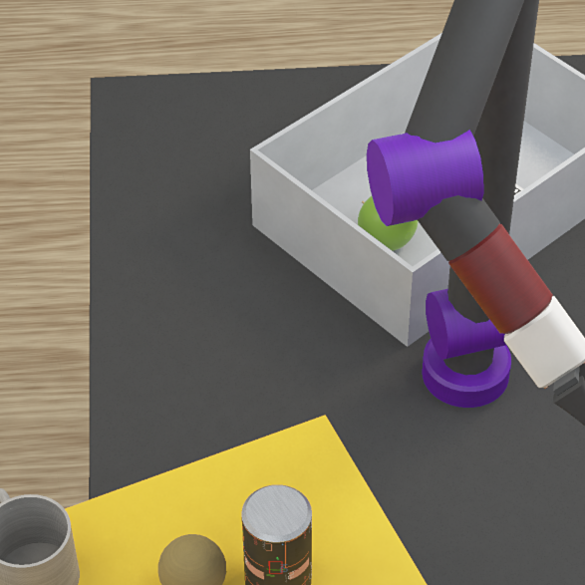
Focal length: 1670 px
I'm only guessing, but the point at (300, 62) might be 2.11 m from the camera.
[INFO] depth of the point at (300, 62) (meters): 3.6
